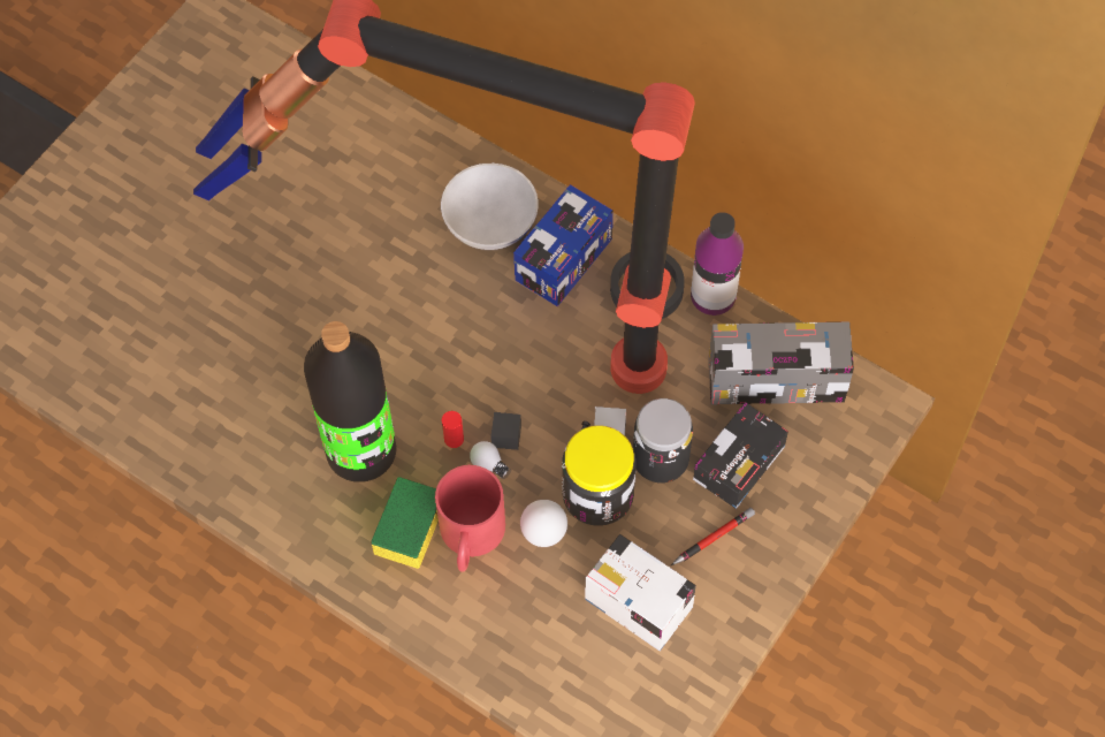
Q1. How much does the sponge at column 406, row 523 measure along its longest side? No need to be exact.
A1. It measures roughly 10cm.

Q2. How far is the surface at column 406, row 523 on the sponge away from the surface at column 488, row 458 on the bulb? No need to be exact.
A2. Roughly 13cm in a straight line.

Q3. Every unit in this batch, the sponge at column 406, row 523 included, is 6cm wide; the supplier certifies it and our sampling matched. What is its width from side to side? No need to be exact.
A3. That's given as 6cm.

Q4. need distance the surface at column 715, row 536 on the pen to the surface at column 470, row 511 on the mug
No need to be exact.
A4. I get 28cm.

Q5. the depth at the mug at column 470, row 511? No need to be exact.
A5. The depth is 231cm.

